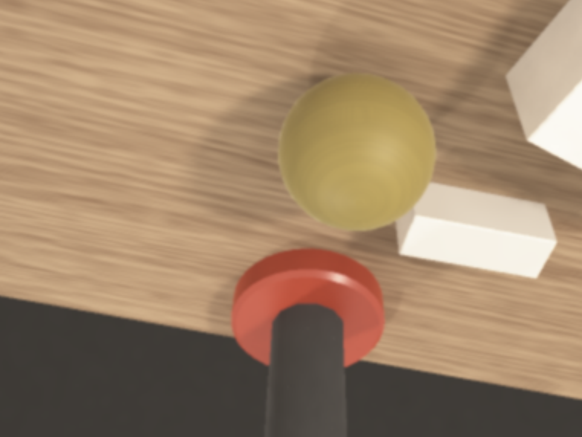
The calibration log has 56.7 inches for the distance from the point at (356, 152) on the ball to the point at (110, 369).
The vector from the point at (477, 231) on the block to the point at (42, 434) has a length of 64.4 inches.
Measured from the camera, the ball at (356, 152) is 13.2 inches away.
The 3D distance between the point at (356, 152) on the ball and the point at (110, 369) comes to 56.7 inches.
